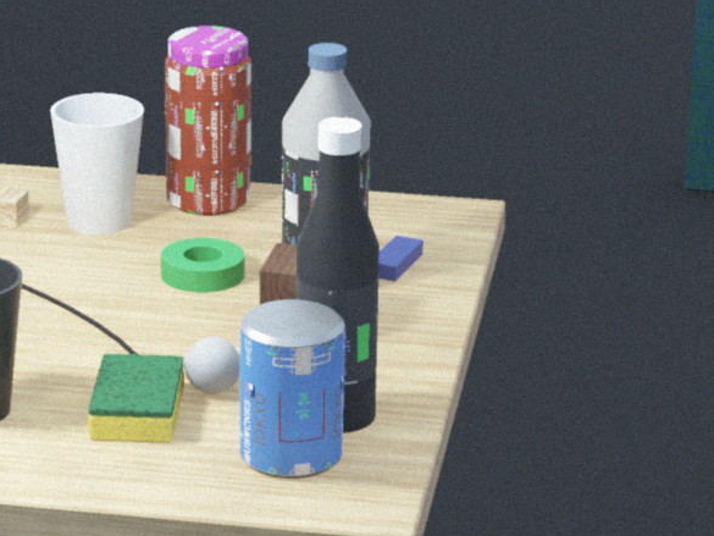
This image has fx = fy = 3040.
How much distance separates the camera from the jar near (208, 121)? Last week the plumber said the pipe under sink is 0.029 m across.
2.6 m
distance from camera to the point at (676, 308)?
4.6 m
